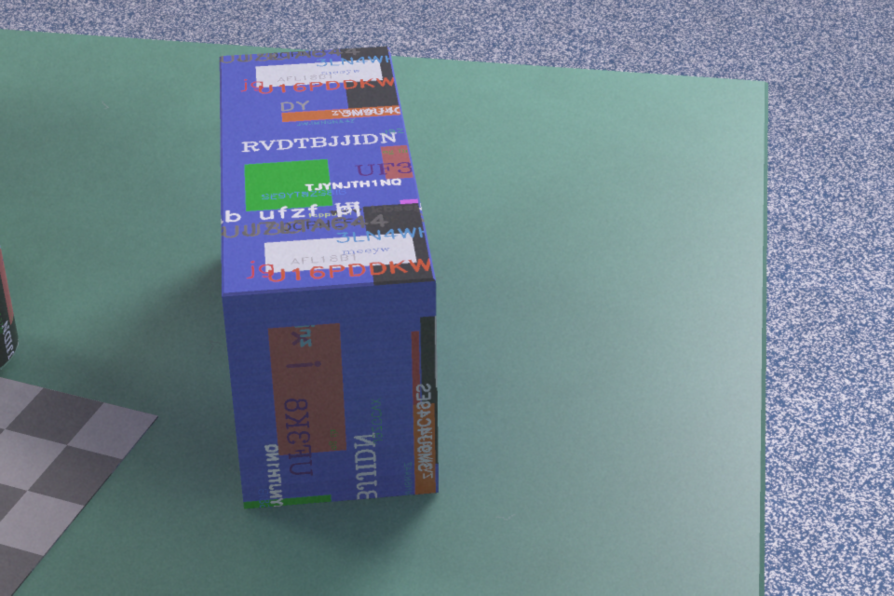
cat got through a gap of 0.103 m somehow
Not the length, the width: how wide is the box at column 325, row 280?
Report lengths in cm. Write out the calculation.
Distance ≈ 52.5 cm
Opposite edges: (221, 283), (432, 266)
Span in the image = √((432 - 221)² + (283 - 266)²) = 212 px
Focal length ≈ 1630 px
True span = distance × span in the image / focal length = 52.5 × 212 / 1630 = 6.8 cm
